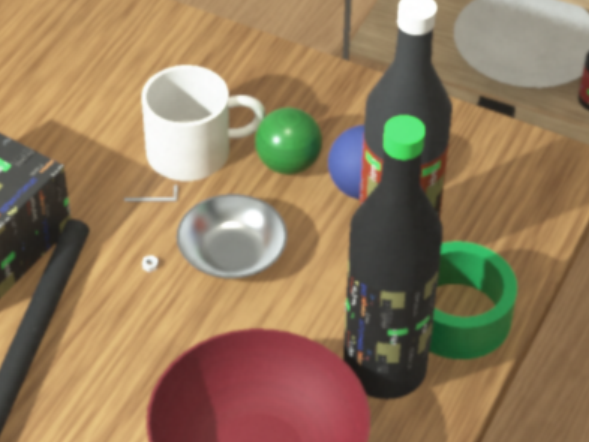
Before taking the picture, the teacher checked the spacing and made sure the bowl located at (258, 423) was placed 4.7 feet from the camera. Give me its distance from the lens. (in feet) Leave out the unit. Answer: 4.7
